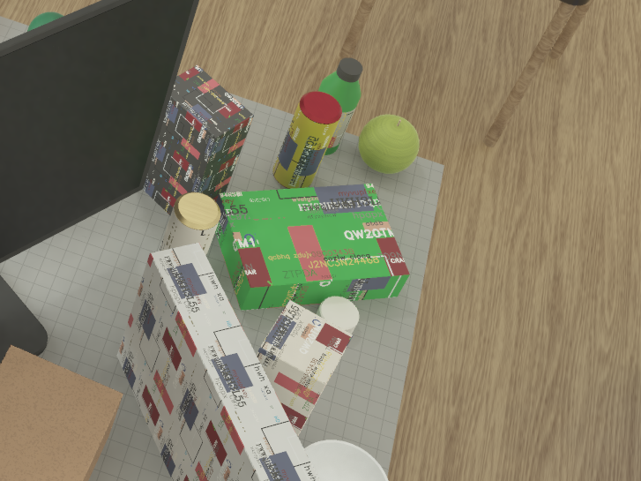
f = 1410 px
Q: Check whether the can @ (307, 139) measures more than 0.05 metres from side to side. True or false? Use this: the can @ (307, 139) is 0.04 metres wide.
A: false
